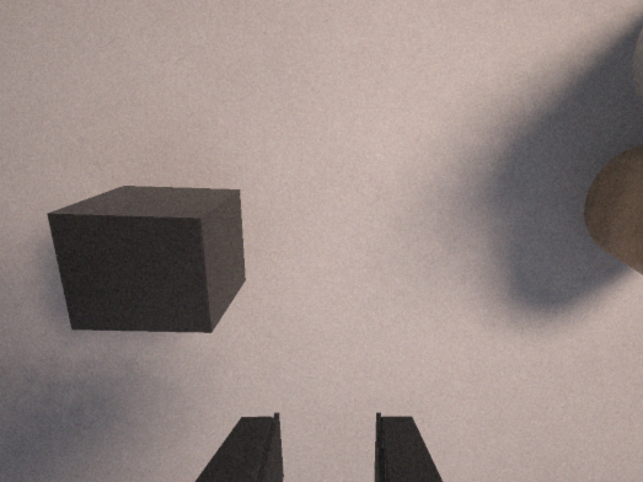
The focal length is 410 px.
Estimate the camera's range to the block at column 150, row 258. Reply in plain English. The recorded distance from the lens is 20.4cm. Relative to the camera, the block at column 150, row 258 sits at a depth of 20.4cm.
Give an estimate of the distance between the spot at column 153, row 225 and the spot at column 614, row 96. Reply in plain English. As the crow flies, the spot at column 153, row 225 to the spot at column 614, row 96 is 25.3cm.
